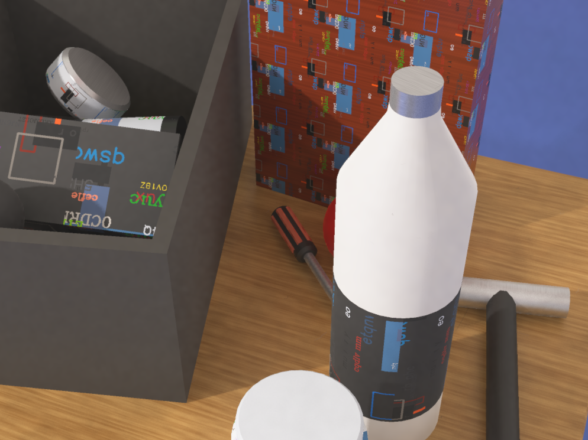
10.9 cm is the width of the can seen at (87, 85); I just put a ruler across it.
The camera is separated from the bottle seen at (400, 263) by 79.1 cm.
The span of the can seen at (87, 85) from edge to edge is 10.9 cm.
